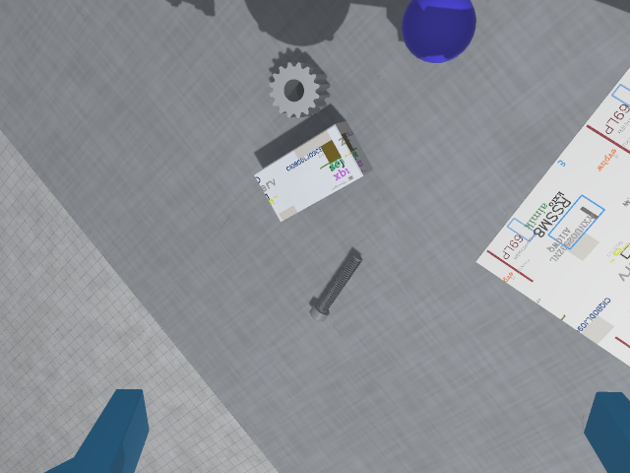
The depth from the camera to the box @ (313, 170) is 334 mm.
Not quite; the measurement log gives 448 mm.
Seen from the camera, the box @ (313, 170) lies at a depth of 448 mm.
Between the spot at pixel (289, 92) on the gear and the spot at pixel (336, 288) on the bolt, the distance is 178 mm.
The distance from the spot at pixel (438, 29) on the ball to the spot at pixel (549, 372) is 299 mm.
